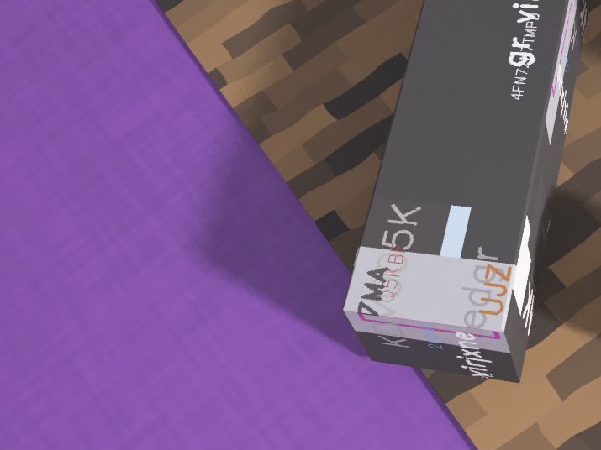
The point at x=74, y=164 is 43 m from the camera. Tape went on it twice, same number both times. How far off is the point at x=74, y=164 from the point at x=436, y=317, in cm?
17 centimeters
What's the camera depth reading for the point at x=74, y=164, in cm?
I think there's been a mix-up: it looks like 43 centimeters, not 43 m.
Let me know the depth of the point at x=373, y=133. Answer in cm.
39.9 centimeters
